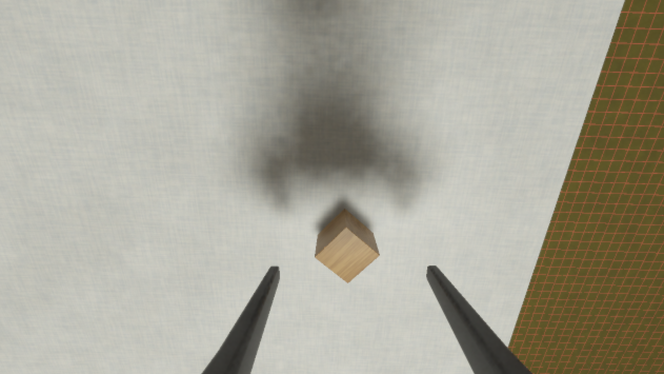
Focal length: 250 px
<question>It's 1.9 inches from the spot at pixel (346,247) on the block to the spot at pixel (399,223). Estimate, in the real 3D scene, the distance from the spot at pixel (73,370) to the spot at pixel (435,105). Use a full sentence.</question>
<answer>Taking depth into account, the spot at pixel (73,370) and the spot at pixel (435,105) are 14.9 inches apart.</answer>
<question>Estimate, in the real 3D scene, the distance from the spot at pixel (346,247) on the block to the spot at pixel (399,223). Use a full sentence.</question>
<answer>The 3D distance between the spot at pixel (346,247) on the block and the spot at pixel (399,223) comes to 1.9 inches.</answer>
